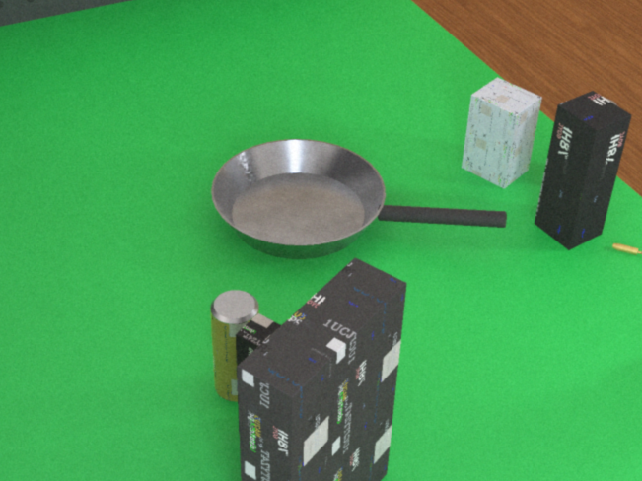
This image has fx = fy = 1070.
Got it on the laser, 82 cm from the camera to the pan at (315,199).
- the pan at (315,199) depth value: 82 cm
